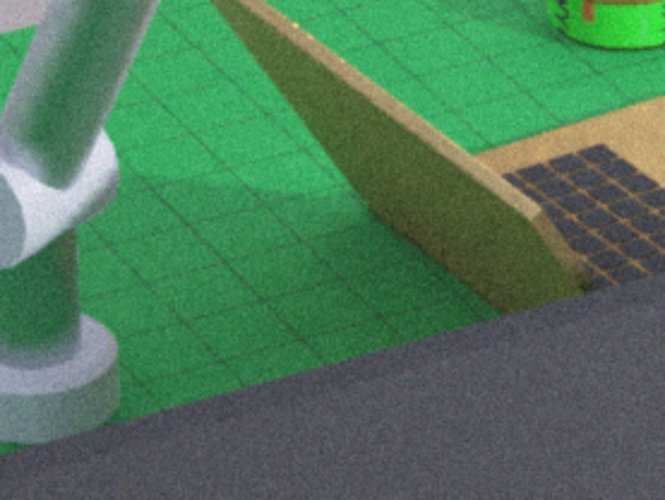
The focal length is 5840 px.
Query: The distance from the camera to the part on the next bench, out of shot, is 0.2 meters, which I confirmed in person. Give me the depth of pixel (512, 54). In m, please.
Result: 3.2
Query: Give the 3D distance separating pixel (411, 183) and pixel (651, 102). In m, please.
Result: 0.3
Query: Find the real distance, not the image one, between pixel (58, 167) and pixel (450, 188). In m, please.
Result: 0.2
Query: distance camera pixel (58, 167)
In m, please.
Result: 2.7
